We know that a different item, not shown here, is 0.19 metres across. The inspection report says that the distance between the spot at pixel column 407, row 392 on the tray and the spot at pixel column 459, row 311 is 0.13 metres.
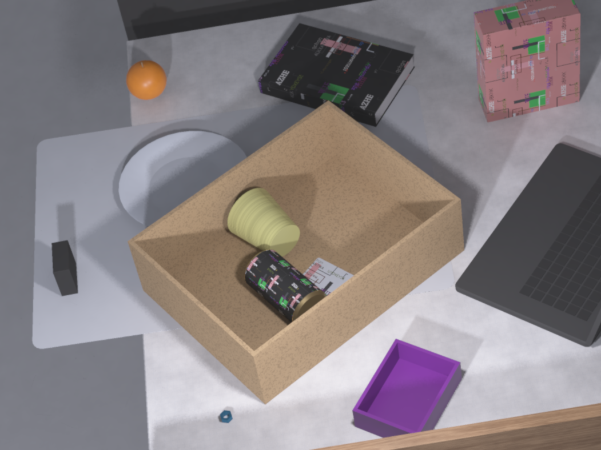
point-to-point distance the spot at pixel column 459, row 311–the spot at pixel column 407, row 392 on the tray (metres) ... 0.13
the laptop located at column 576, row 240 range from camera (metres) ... 1.96
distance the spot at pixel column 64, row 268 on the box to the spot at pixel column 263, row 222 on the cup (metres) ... 0.25
